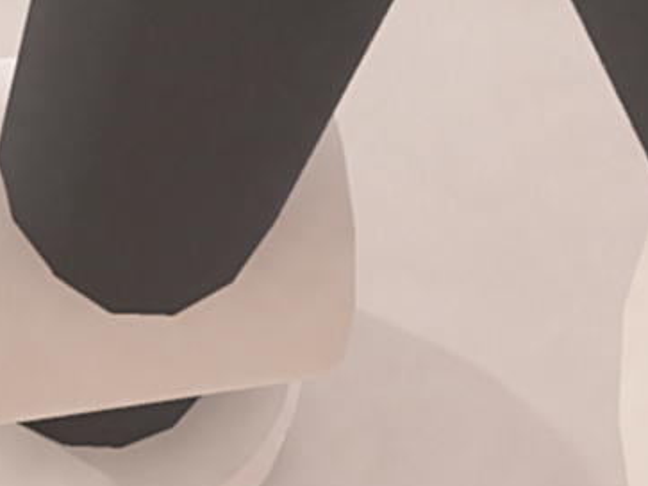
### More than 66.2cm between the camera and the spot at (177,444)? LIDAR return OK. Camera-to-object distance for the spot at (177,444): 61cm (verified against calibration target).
no

